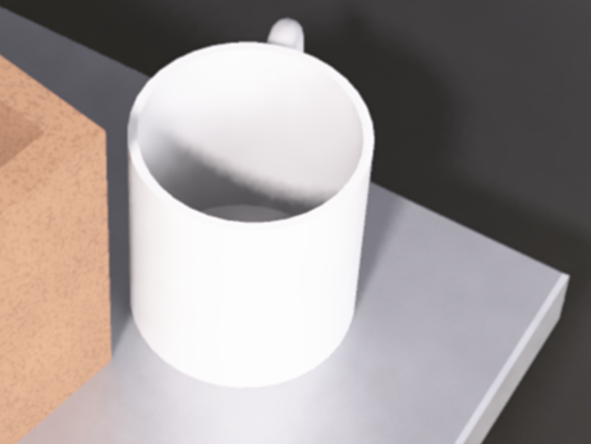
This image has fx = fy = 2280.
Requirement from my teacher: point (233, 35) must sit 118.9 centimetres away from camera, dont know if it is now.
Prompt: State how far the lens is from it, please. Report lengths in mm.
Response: 955

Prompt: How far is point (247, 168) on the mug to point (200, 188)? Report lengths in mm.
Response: 18

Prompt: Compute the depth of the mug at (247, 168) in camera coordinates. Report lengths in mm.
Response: 793

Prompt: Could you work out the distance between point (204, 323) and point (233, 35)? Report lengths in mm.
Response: 241

